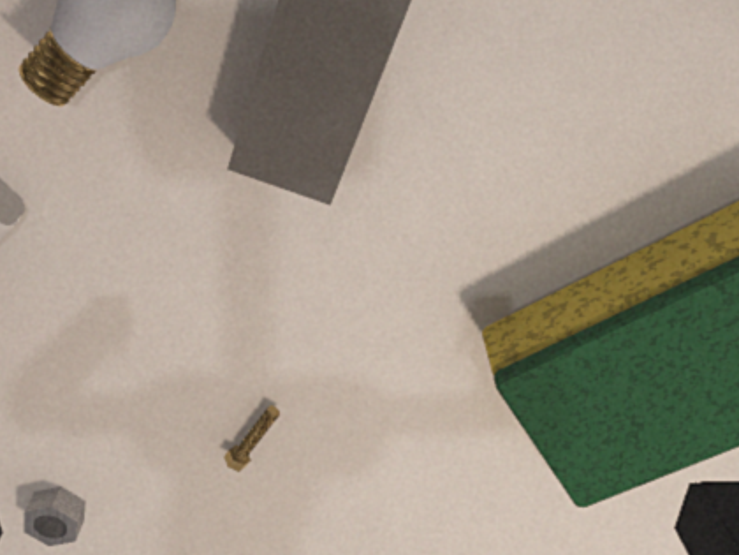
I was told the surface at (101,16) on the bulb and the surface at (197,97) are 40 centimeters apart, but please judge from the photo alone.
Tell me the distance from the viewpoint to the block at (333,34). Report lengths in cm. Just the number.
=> 17.2
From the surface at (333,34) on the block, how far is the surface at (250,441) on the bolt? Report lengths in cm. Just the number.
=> 13.9
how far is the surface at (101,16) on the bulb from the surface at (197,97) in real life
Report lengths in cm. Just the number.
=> 3.9
